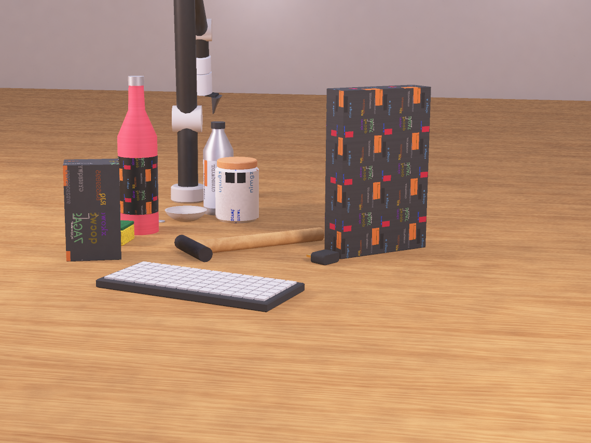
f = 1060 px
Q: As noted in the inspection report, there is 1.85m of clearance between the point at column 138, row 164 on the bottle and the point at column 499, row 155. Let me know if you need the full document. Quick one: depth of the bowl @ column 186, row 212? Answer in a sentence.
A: It's 2.83m away.
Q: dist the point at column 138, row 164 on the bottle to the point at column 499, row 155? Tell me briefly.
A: 1.85m
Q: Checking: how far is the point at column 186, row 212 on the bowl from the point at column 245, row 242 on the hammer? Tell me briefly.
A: 0.43m
